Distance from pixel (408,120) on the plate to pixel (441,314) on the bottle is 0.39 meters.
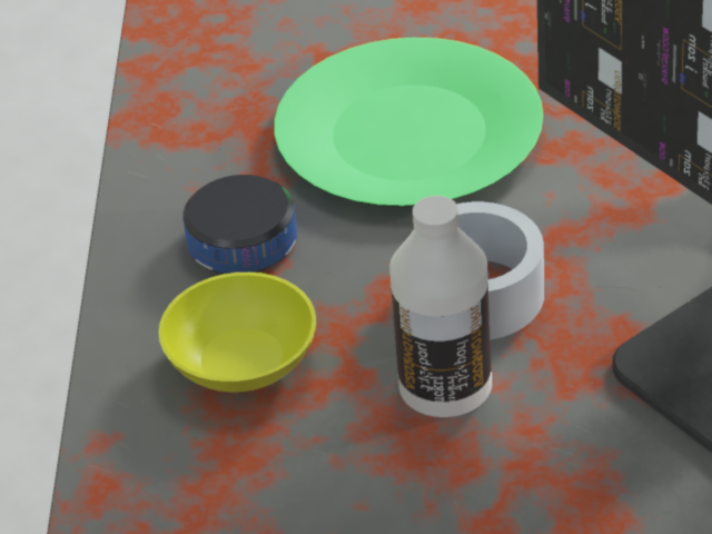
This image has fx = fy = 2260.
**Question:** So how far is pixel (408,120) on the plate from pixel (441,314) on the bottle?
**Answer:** 0.39 meters

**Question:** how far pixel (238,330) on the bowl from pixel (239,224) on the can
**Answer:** 0.1 meters

